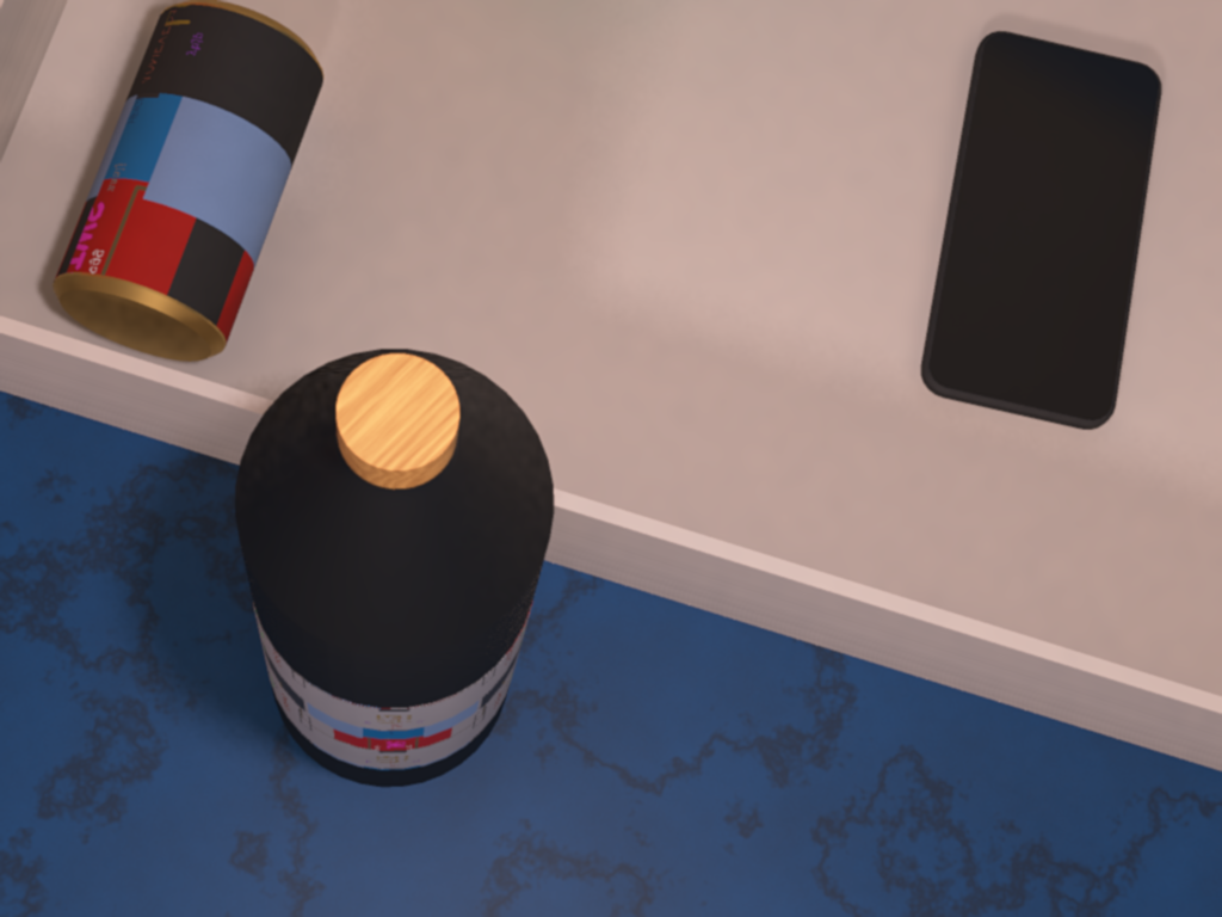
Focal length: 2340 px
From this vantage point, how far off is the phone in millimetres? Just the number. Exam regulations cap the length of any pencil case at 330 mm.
932

